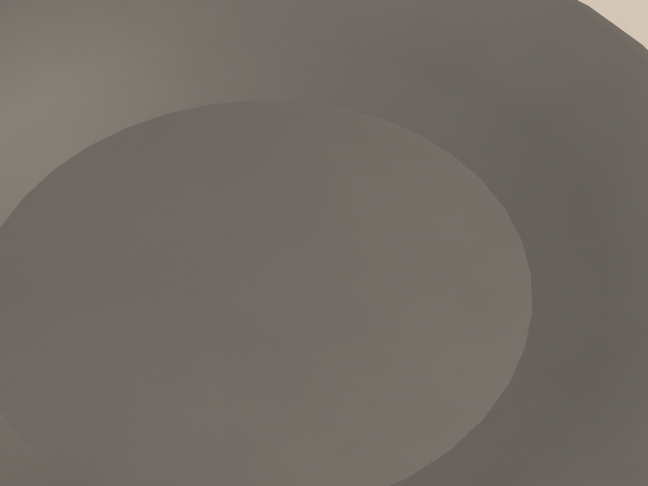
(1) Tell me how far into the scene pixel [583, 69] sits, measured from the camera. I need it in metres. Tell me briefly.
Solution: Roughly 0.4 m.
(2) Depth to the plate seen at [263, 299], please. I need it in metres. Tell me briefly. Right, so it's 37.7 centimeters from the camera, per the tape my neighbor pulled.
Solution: It's 0.377 m away.
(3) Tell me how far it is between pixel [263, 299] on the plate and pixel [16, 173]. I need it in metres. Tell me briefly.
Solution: 0.073 m
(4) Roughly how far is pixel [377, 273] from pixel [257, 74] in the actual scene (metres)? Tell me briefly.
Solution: It comes to 0.074 m.
